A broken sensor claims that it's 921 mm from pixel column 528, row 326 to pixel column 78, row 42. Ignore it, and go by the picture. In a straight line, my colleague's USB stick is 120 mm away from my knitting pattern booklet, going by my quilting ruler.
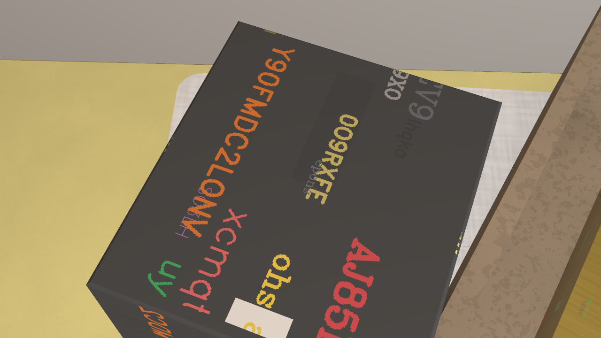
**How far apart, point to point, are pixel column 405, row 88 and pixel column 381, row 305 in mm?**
approximately 56mm

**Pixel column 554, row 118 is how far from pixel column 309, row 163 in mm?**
approximately 152mm

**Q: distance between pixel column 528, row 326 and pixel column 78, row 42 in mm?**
approximately 592mm

